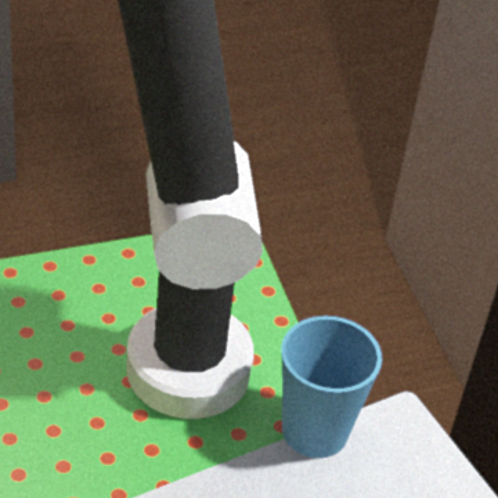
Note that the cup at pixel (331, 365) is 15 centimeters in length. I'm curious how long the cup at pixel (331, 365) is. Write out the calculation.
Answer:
Actual size = 15.0 cm (given)
No estimate is needed, so the answer is 15.0 cm.
